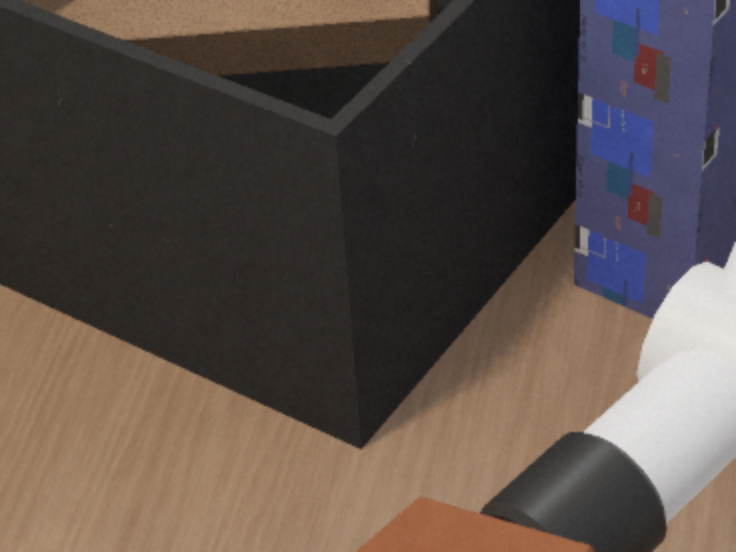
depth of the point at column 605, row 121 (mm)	847
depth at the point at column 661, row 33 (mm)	799
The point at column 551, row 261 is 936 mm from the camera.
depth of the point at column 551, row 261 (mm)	936
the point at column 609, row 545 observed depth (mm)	648
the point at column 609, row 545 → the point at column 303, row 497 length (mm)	219
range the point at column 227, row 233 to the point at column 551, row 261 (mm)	184
